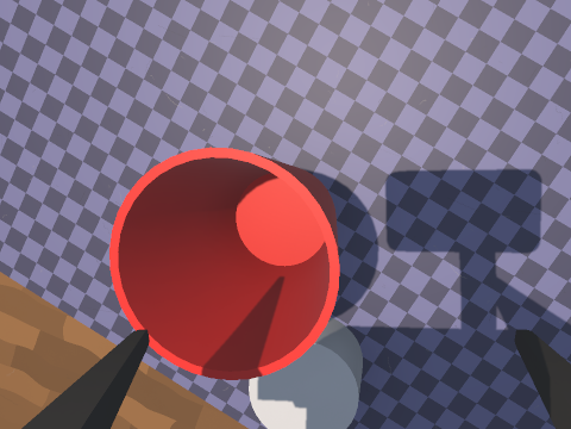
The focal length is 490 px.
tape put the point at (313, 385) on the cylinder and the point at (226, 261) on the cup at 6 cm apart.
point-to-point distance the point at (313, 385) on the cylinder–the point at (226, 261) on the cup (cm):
6
